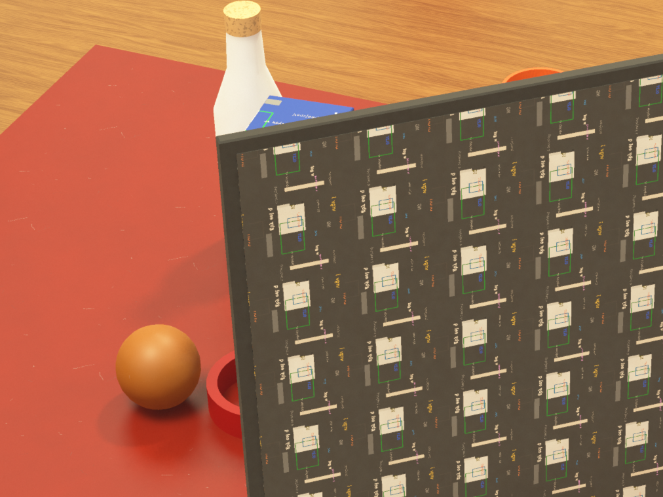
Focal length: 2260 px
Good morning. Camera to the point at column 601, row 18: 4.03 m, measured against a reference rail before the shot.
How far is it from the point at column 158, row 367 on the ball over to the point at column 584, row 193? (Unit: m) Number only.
0.54
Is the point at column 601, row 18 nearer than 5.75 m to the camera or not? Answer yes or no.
yes
